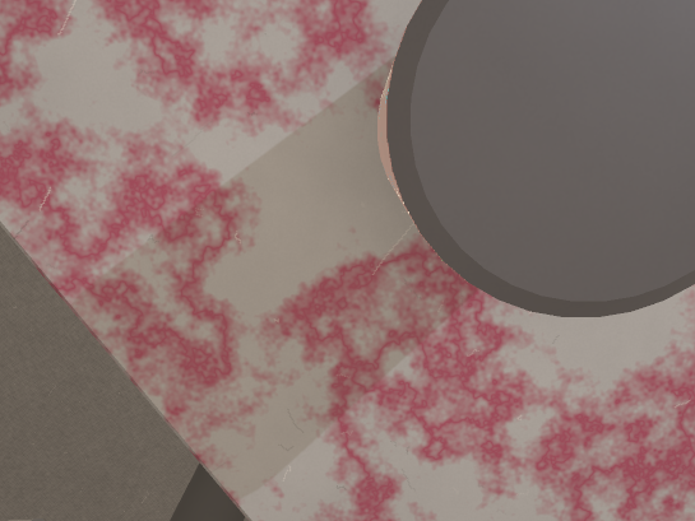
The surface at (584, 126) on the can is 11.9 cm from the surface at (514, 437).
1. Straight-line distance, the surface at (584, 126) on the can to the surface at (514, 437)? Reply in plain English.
I get 11.9 cm.
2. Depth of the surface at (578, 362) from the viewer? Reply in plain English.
19 cm from the camera.
